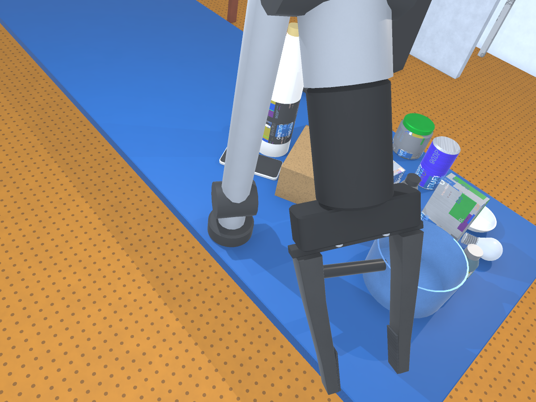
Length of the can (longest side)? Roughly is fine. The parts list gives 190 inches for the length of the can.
Roughly 5 inches. The 190 inches figure must have the wrong number or unit.
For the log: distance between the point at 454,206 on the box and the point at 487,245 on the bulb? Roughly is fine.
Approximately 6 inches.
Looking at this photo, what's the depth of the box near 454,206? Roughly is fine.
It's about 32 inches away.
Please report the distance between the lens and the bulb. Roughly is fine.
34 inches.
